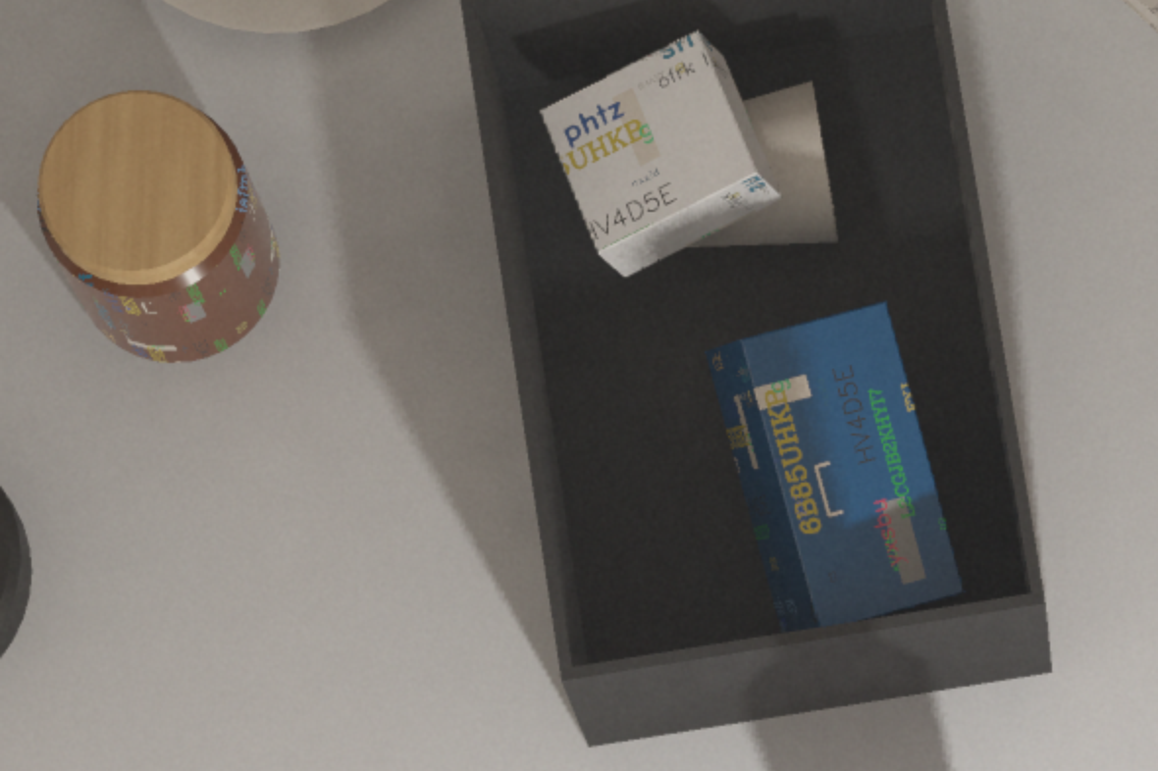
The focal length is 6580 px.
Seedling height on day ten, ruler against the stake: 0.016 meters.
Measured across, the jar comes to 0.09 meters.
